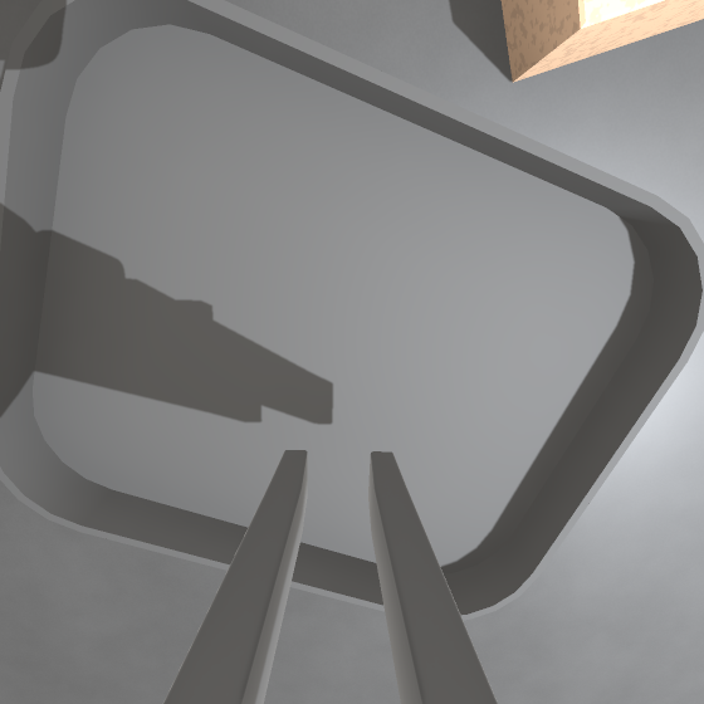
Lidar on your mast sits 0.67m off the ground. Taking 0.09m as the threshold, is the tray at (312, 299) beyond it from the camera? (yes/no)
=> yes
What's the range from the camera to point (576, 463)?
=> about 0.16m
